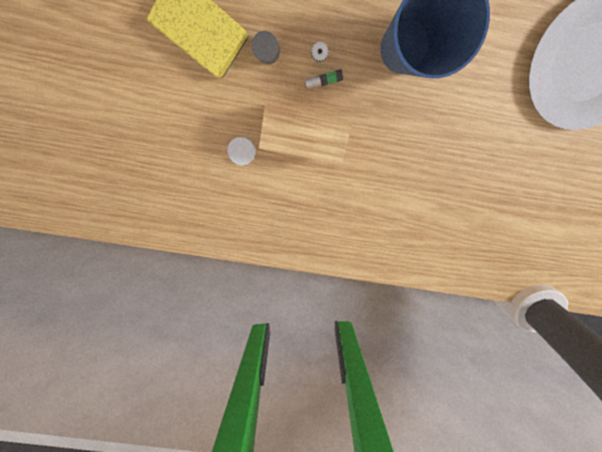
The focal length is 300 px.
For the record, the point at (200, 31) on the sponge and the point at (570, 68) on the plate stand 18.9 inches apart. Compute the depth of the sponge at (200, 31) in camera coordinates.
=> approximately 14.4 inches
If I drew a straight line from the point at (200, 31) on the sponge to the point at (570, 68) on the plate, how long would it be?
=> 18.9 inches
